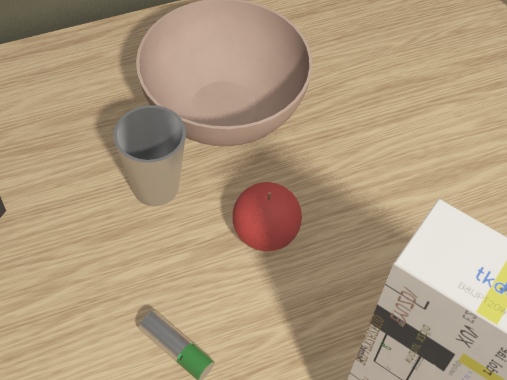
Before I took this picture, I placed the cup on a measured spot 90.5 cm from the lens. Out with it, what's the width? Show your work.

Depth ≈ 90.5 cm (as stated)
Edges: (120, 155), (183, 155)
Size in the image = 183 − 120 = 63 px
Focal length ≈ 770 px
Real size = depth × size in the image ÷ focal length = 90.5 × 63 ÷ 770 = 7.4 cm
